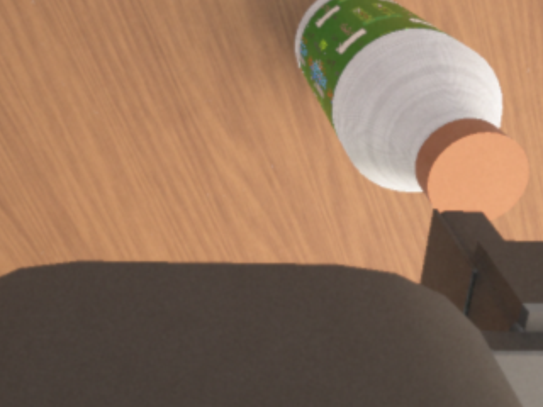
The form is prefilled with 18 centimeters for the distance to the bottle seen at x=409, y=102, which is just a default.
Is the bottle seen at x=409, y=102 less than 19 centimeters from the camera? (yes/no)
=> no
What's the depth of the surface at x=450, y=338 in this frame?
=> ~9 centimeters
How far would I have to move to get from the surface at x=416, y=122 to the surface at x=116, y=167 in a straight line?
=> ~21.3 centimeters
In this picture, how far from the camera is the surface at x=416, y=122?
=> ~22 centimeters
